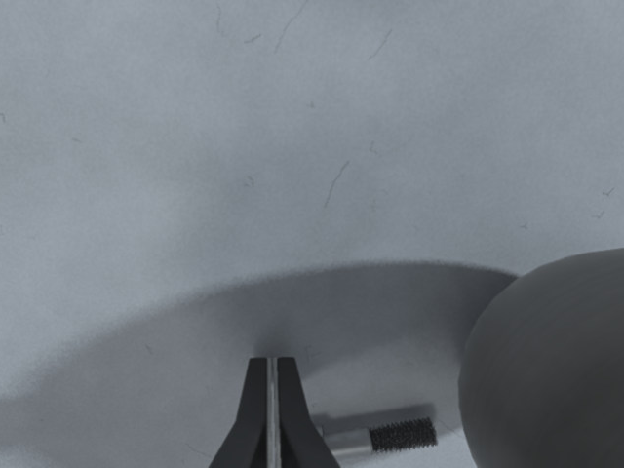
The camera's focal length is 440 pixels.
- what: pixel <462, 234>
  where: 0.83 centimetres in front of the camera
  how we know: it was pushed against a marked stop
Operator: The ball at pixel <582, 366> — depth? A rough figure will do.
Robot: 8 centimetres
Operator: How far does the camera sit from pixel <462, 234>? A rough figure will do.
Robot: Roughly 12 centimetres. The 0.83 centimetres figure must have the wrong number or unit.
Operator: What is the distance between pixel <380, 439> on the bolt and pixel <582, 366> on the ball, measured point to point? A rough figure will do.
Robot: 7 centimetres
